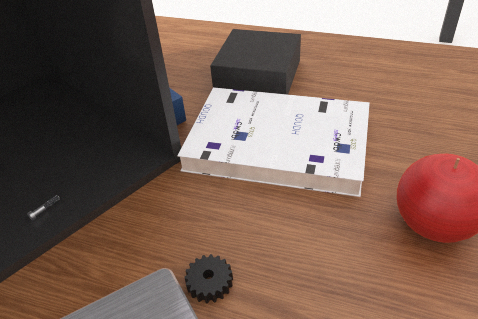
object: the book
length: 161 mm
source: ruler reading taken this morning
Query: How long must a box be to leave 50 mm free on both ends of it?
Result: 261 mm
